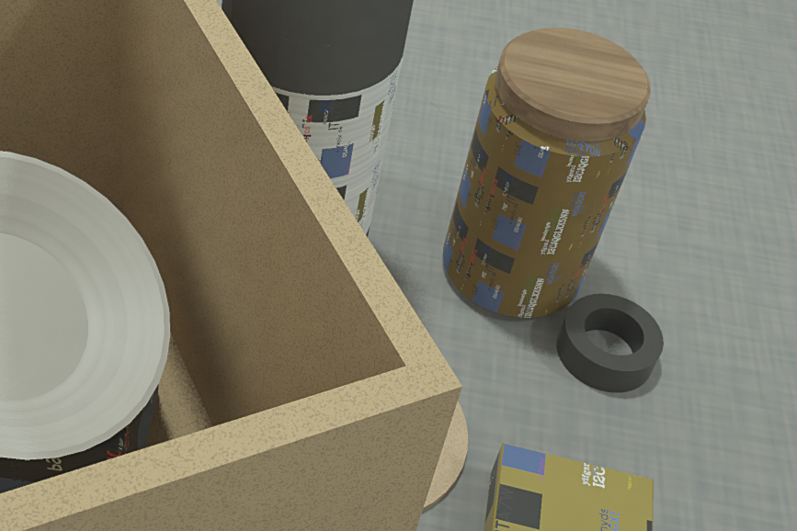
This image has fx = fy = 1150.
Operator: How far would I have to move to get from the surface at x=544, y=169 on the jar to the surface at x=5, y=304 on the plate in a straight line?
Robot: Around 26 cm
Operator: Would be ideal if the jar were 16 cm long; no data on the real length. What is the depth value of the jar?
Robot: Around 55.5 cm
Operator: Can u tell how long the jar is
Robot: Around 15.8 cm
